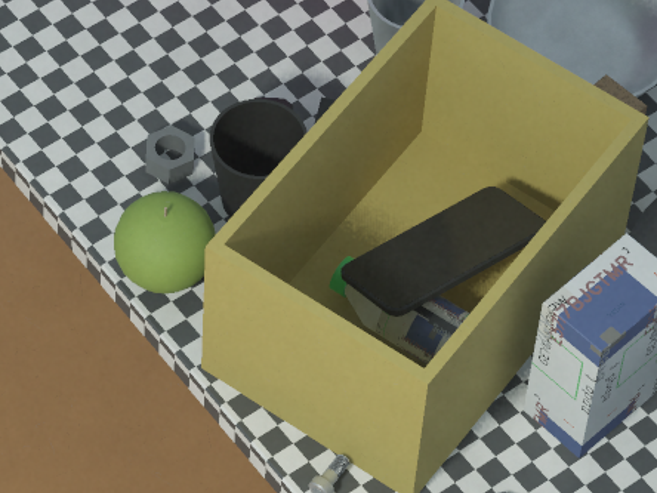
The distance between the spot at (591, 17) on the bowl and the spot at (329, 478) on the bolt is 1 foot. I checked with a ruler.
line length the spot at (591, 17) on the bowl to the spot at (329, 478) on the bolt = 1 foot
